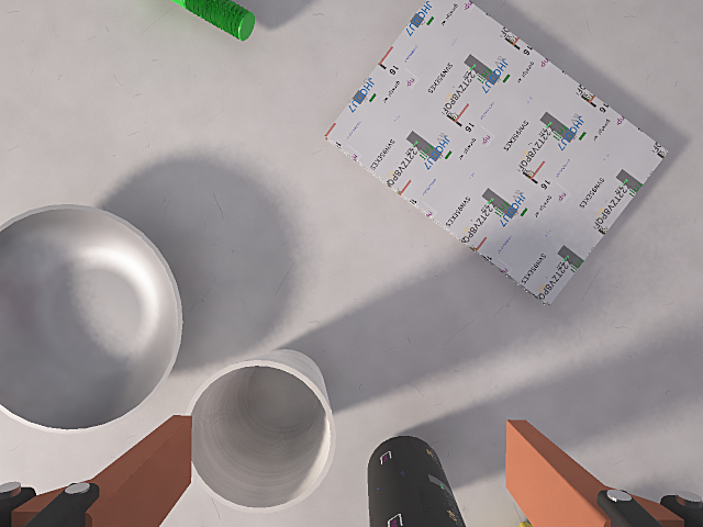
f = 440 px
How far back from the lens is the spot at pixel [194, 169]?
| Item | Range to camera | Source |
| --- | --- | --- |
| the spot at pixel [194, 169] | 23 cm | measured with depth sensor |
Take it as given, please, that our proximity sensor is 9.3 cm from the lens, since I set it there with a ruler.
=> It's 23 cm away.
